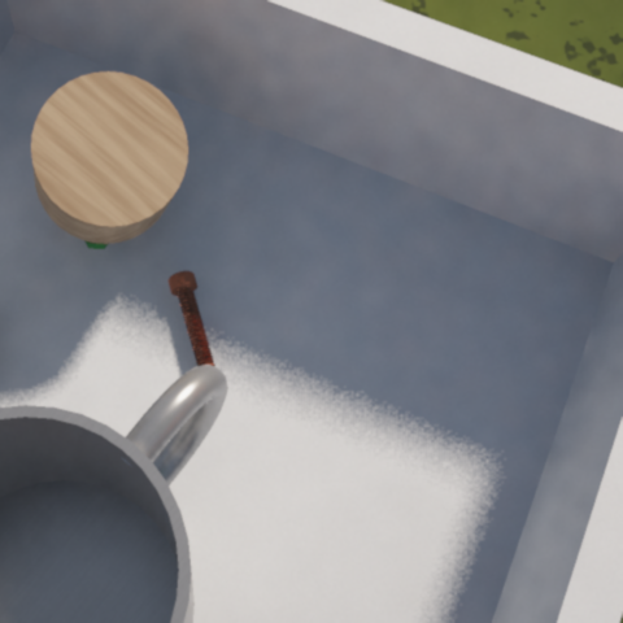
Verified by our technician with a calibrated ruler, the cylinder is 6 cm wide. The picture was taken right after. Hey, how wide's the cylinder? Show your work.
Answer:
Real size ≈ 6.0 cm, as given
So the width is 6.0 cm.
